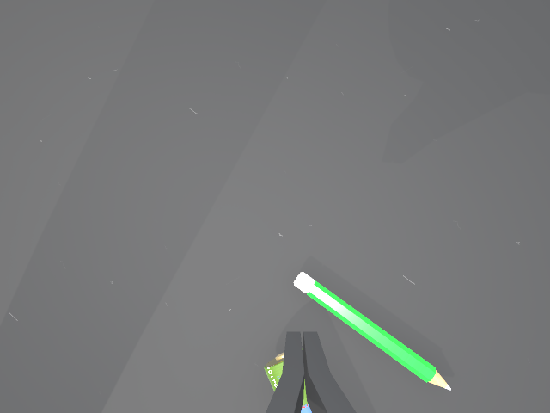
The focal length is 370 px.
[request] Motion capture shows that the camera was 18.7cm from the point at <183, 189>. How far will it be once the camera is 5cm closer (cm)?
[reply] 13.7
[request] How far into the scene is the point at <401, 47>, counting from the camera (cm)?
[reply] 19.1
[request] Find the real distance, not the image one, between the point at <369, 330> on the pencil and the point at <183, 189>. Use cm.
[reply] 11.1
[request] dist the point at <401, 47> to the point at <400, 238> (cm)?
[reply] 9.9
